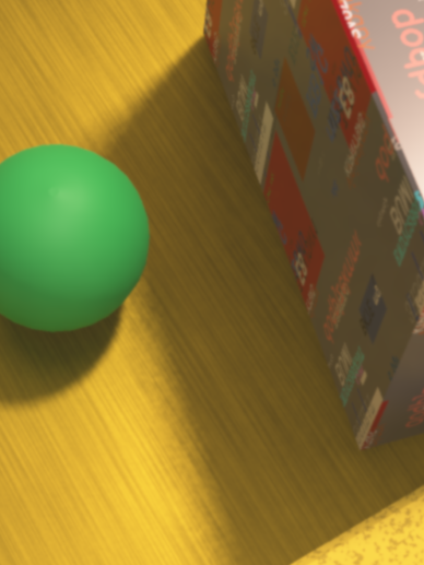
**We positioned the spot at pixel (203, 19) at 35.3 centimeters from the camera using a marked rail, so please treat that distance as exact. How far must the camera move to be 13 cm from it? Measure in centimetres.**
22.3 cm

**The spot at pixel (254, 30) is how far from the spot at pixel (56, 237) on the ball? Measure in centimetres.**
approximately 6.1 cm

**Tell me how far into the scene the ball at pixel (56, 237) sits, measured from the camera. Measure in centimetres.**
approximately 28.5 cm

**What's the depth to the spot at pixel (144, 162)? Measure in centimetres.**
approximately 33.5 cm

